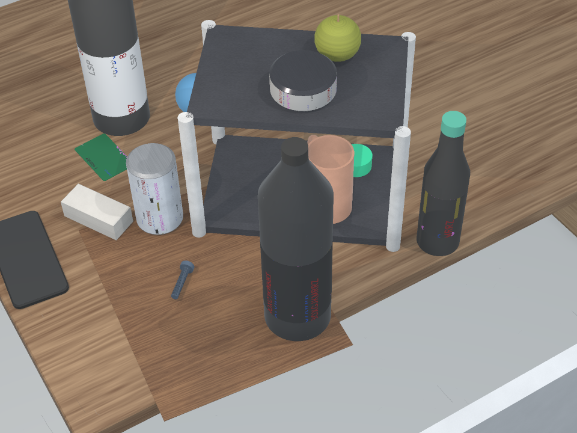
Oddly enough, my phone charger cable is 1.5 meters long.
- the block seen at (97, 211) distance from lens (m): 1.52
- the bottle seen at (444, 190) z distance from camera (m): 1.4
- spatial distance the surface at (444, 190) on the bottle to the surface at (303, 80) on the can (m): 0.23
